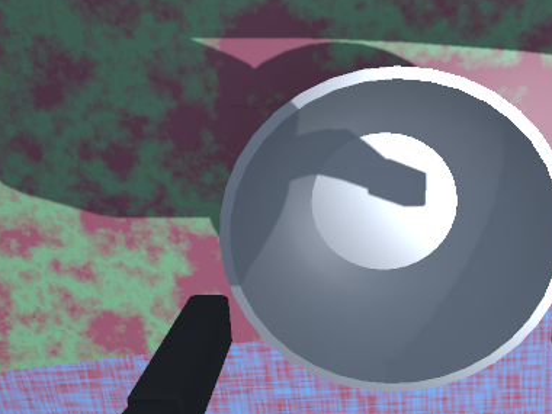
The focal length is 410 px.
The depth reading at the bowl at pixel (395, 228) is 5.7 inches.
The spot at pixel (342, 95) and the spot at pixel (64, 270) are 5.2 inches apart.
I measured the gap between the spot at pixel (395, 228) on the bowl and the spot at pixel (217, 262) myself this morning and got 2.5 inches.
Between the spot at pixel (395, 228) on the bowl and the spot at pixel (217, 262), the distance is 2.5 inches.
